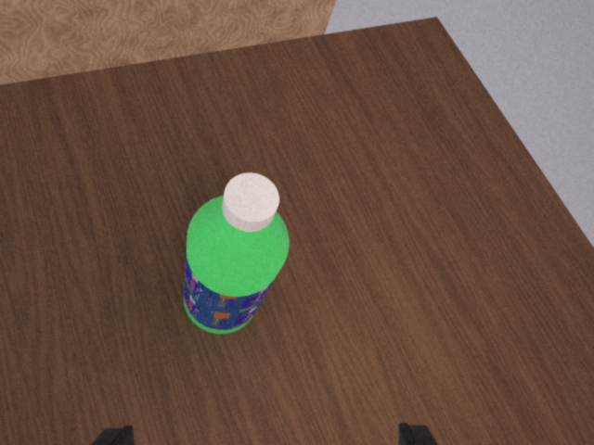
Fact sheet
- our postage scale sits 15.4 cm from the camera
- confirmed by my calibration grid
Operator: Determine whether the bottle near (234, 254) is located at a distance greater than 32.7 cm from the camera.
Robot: no
